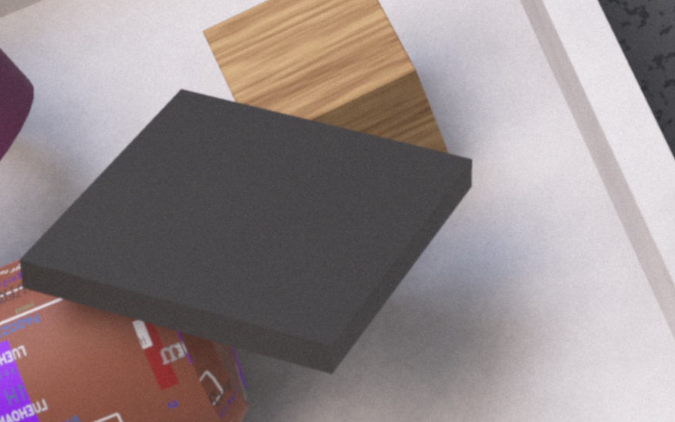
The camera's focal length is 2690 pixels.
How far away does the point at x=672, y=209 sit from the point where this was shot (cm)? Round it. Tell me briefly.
The depth is 61 cm.
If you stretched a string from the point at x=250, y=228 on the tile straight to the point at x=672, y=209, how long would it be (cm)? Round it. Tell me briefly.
10 cm
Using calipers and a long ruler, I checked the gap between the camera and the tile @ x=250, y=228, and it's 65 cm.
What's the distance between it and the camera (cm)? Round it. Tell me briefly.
65 cm from the camera.
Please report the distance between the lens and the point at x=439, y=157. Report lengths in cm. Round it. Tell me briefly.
The camera is 67 cm from the point at x=439, y=157.
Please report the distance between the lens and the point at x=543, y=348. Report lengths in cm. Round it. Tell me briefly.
69 cm.
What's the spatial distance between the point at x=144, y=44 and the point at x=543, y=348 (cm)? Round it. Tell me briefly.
17 cm
